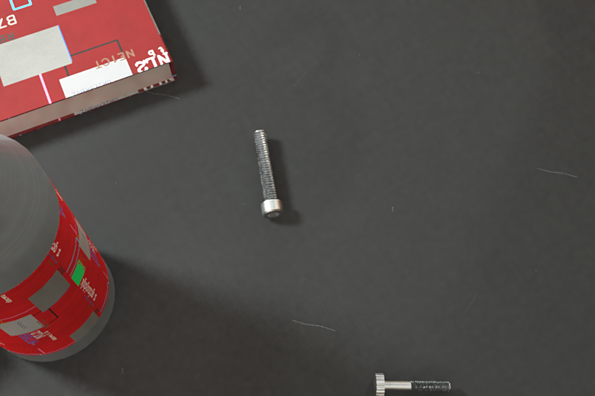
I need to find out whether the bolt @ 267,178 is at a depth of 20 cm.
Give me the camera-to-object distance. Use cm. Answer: about 41.3 centimetres
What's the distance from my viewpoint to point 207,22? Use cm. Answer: about 47.2 centimetres
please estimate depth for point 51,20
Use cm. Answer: about 44.5 centimetres
